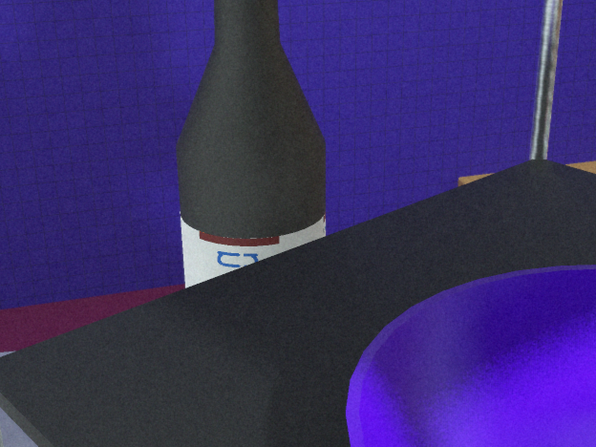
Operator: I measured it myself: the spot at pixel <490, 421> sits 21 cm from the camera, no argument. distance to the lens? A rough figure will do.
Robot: 21 cm
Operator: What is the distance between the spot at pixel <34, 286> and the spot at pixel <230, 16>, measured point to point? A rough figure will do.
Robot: 212 cm
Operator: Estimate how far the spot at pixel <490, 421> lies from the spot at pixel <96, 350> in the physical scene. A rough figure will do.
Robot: 11 cm
